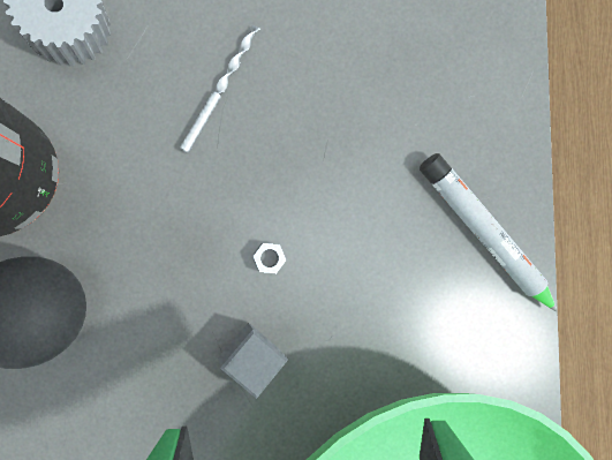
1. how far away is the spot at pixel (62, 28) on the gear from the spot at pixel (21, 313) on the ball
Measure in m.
0.108m
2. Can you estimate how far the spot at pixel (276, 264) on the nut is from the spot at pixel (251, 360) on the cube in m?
0.042m
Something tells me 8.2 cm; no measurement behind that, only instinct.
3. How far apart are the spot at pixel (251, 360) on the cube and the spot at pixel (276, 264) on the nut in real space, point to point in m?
0.042m
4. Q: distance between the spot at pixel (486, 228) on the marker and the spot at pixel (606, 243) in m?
1.156m
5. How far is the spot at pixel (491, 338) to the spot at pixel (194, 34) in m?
0.209m
